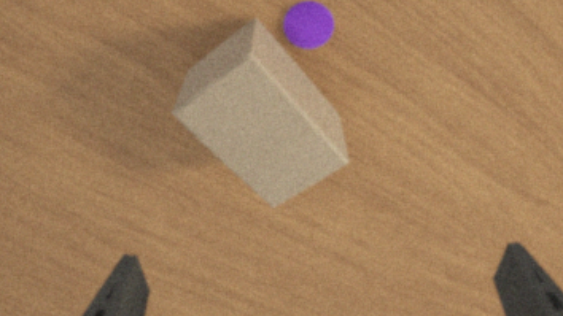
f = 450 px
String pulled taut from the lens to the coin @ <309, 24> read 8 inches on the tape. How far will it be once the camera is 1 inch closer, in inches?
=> 7
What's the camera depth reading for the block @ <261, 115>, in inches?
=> 7
